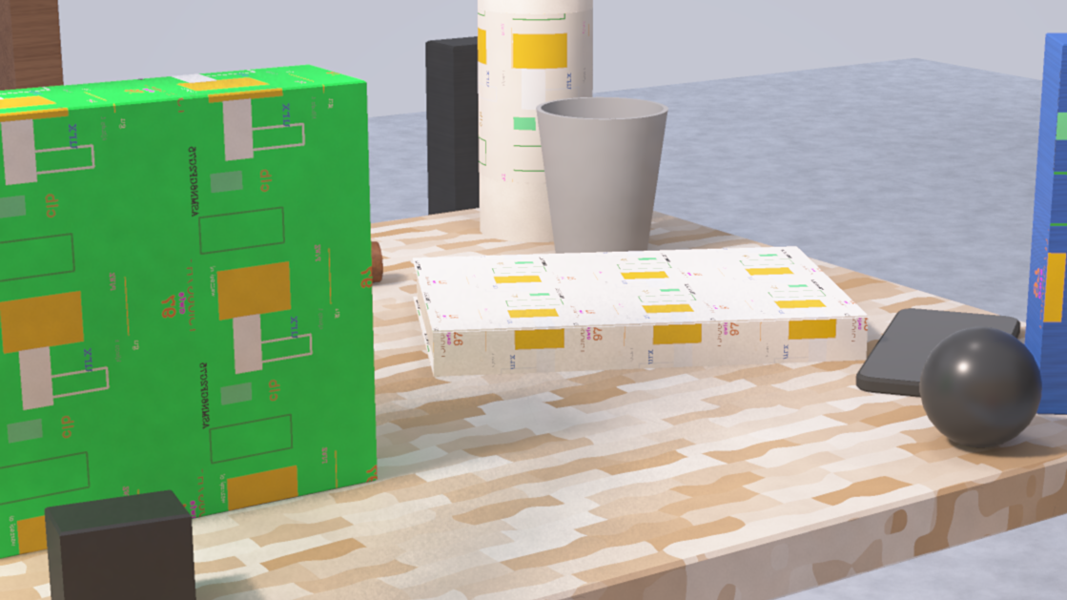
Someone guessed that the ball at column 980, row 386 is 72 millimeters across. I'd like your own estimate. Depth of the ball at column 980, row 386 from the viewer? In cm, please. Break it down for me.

Physical span ≈ 5.6 cm
Edge pixels: (938, 344), (1023, 430)
Apparent span = sqrt((1023 - 938)^2 + (430 - 344)^2) = 121 px
Focal length ≈ 2080 px
Depth = focal length * physical span / apparent span = 2080 * 5.6 / 121 = 96.3 cm
